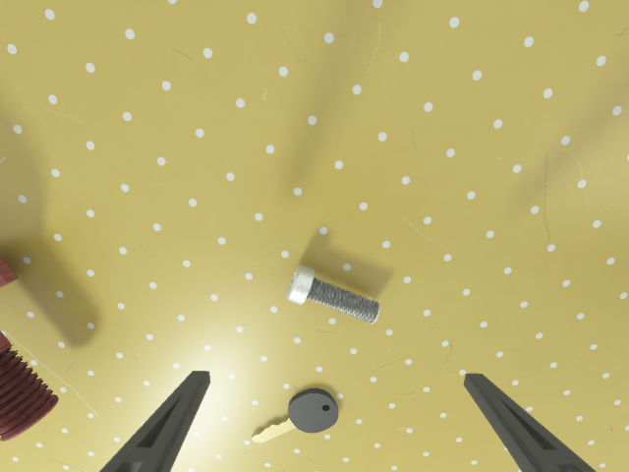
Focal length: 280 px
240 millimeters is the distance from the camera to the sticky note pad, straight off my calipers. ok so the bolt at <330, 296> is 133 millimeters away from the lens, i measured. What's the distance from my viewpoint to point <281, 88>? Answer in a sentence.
That's 120 millimeters.

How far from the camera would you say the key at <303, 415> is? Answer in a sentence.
The camera is 164 millimeters from the key at <303, 415>.

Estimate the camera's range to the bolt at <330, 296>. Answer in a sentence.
The depth is 133 millimeters.

